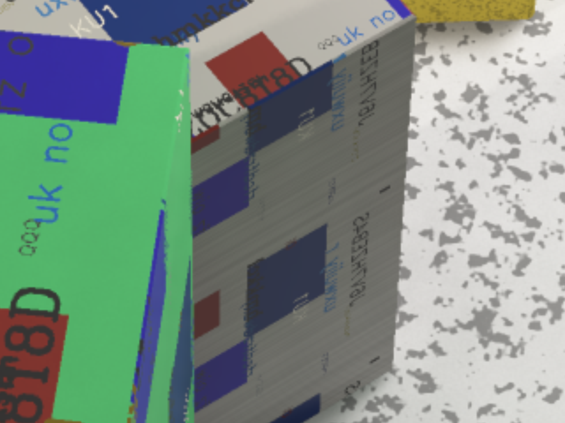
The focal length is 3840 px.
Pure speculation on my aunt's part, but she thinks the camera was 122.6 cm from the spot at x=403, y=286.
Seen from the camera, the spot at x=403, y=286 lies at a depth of 107.2 cm.
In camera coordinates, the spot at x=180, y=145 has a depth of 84.7 cm.
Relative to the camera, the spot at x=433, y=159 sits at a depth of 109.7 cm.
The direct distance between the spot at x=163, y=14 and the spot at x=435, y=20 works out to 21.3 cm.
